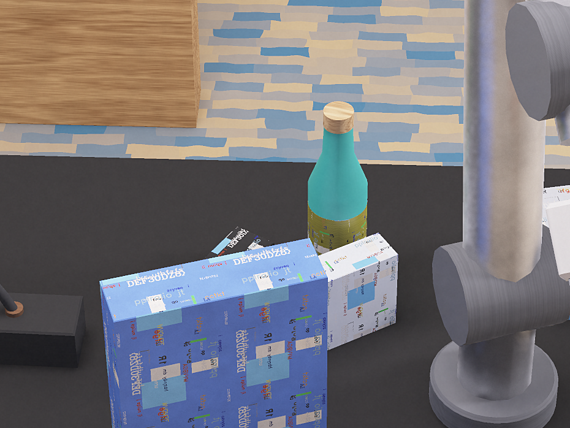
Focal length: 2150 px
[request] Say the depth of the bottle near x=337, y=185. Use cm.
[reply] roughly 213 centimeters
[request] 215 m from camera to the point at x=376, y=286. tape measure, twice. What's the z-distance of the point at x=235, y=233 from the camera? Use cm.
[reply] roughly 225 centimeters
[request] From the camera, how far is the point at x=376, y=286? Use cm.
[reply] I think there's been a mix-up: it looks like 215 centimeters, not 215 m.
